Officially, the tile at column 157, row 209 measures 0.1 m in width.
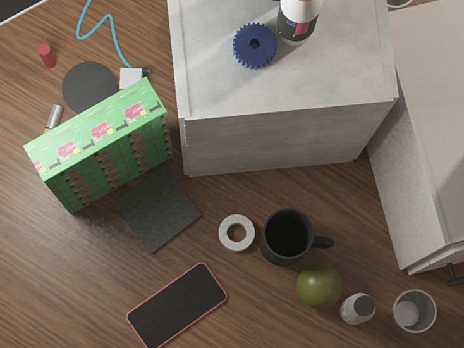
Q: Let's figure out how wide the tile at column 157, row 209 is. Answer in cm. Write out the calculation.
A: Physical size ≈ 10.0 cm (your figure)
So the width is 10.0 cm.
